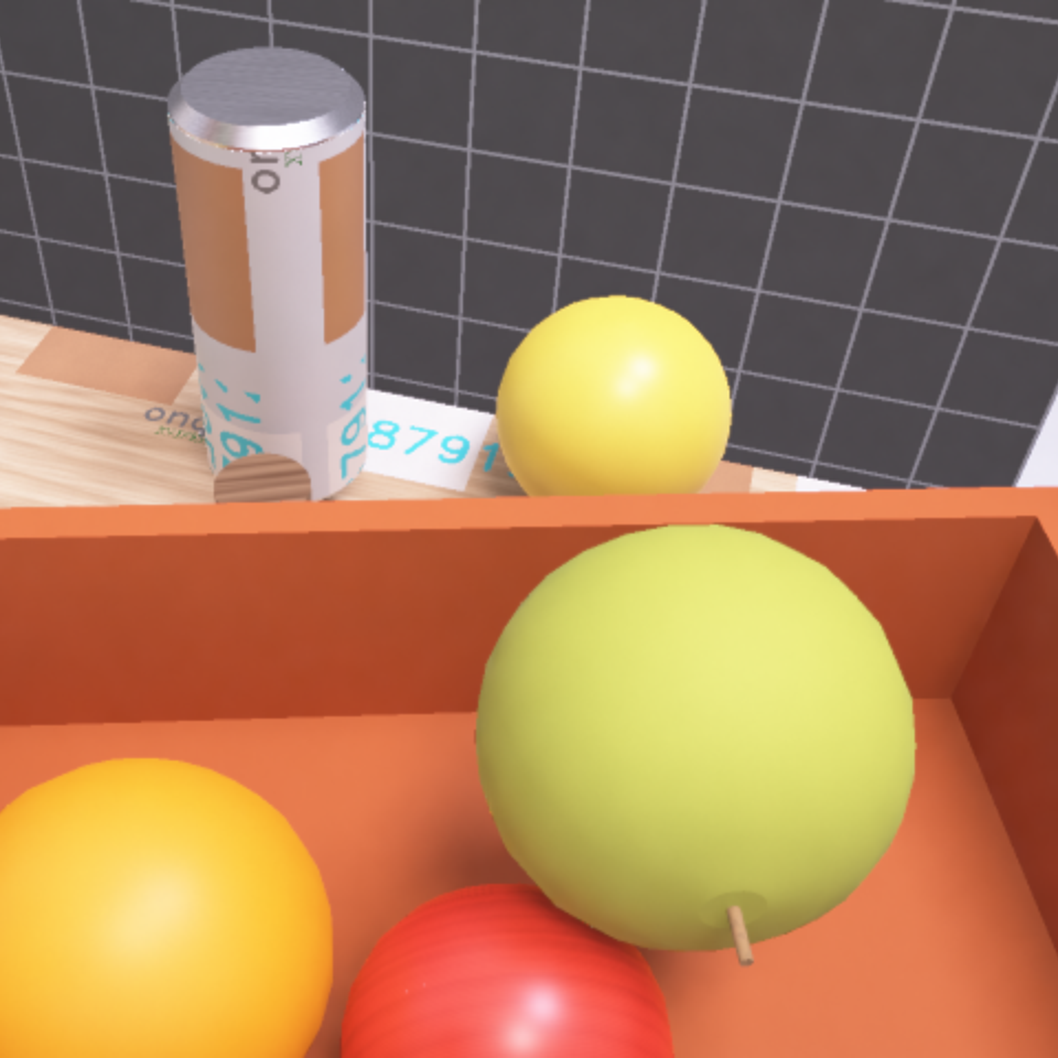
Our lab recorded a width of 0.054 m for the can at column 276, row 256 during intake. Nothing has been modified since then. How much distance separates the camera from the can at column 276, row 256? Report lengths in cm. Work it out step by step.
Actual size = 5.4 cm (given)
Edges: (187, 274), (363, 272)
Apparent size = √((363 − 187)² + (274 − 272)²) = 176 px
Focal length ≈ 1370 px
Depth = focal length × actual size / apparent size = 1370 × 5.4 / 176 = 42.0 cm
